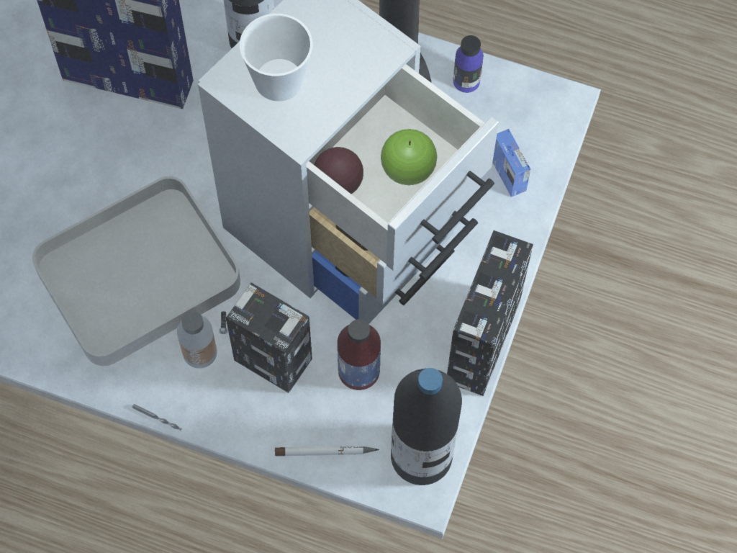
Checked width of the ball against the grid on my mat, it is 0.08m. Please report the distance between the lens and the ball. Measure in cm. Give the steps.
Actual size = 8.0 cm (given)
Opposite edges: (324, 151), (361, 180)
Size in the image = sqrt((361 - 324)^2 + (180 - 151)^2) = 47 px
Focal length: about 1620 px
Depth = focal length * actual size / size in the image = 1620 * 8.0 / 47 = 275.7 cm
